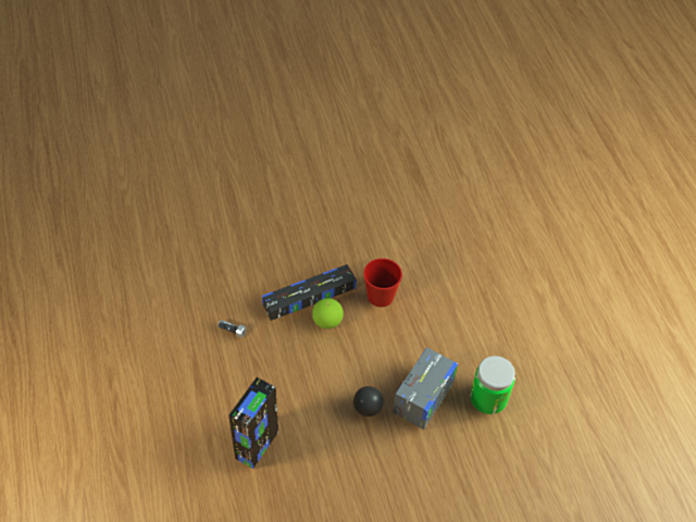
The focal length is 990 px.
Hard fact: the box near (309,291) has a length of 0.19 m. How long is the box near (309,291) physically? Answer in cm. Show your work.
Real span ~ 19.0 cm, as given
So the length is 19.0 cm.
